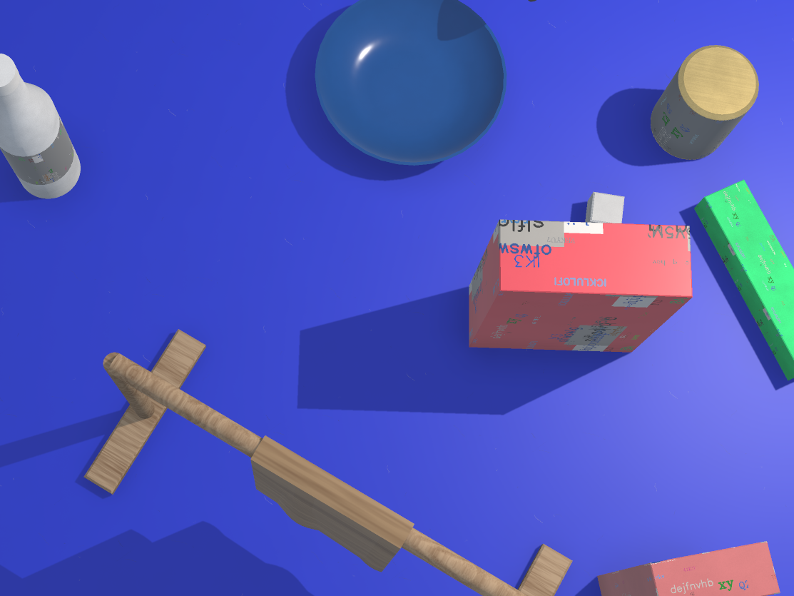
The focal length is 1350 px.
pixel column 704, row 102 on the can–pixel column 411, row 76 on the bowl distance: 29 centimeters
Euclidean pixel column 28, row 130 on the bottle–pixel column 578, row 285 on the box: 48 centimeters
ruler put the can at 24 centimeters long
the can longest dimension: 24 centimeters
